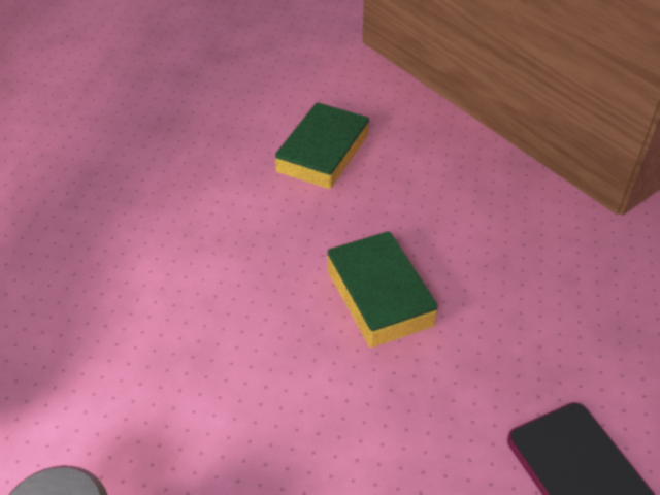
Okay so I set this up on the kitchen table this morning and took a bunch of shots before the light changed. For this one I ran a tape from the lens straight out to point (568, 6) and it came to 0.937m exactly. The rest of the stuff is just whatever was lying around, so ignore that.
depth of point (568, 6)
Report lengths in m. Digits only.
0.937

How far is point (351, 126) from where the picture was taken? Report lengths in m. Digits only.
1.097

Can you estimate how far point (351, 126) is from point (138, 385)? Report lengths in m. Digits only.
0.458

